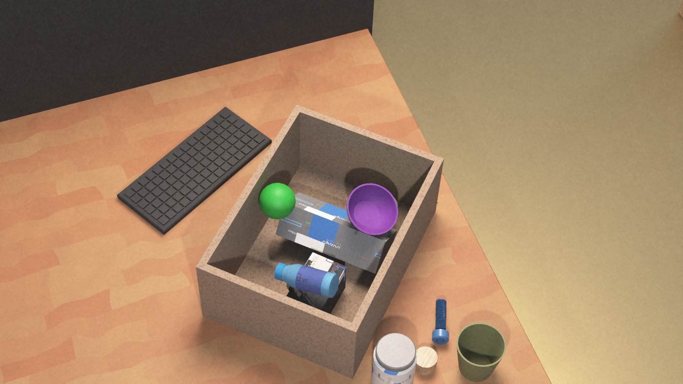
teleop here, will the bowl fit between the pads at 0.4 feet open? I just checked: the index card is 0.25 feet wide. yes
